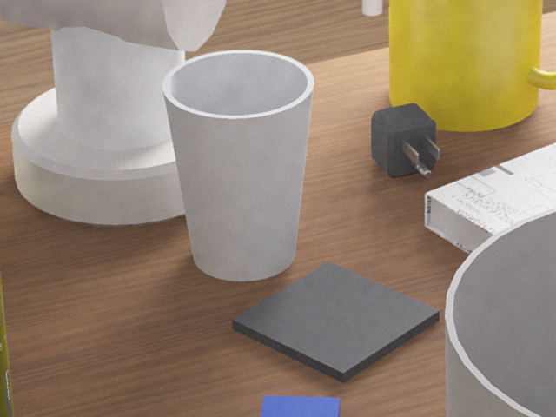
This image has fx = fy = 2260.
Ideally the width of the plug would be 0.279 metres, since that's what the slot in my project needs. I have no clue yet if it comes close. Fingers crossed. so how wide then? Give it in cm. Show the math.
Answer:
Distance from the camera ≈ 124.2 cm
Endpoints: (371, 140), (435, 140)
Size in pixels = 435 - 371 = 64 px
Real size = distance from the camera · size in pixels / focal length = 124.2 · 64 / 2260 = 3.5 cm
